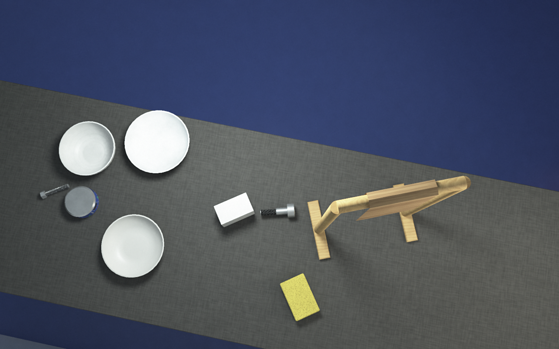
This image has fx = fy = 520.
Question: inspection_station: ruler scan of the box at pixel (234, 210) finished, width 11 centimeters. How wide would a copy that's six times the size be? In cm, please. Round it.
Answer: 66 centimeters

